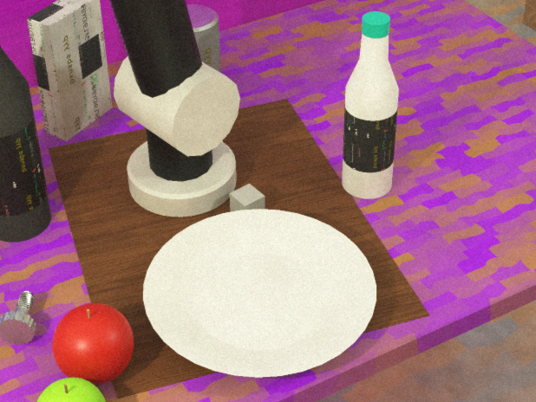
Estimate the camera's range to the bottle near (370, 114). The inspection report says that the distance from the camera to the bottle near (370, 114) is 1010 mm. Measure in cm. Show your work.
Depth = 101.0 cm (from the question)
No estimate is needed, so the answer is 101.0 cm.
